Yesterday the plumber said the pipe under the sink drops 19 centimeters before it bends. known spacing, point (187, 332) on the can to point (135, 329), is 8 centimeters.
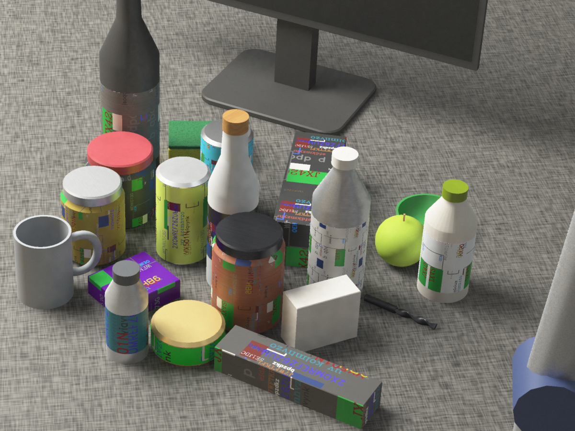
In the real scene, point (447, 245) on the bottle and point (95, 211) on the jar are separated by 56 centimeters, point to point.
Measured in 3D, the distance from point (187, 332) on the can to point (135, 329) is 8 centimeters.
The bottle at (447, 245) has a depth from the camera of 242 centimeters.
